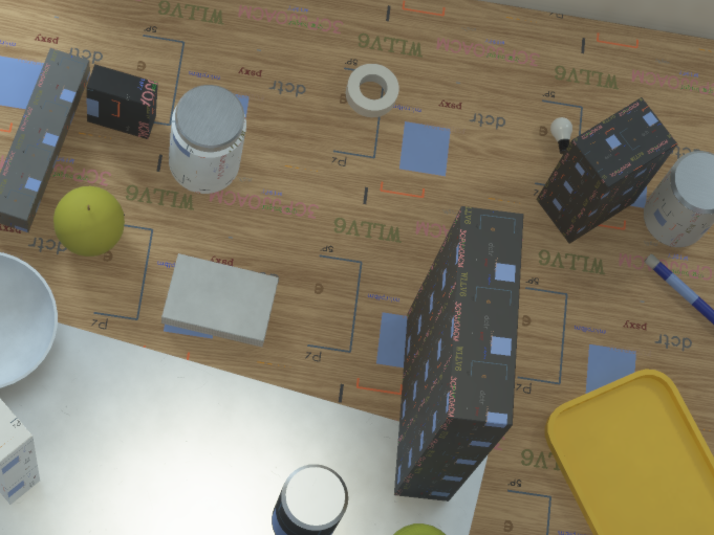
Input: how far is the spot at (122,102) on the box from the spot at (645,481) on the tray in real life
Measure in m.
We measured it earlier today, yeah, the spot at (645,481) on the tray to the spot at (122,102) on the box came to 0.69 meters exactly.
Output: 0.69 meters
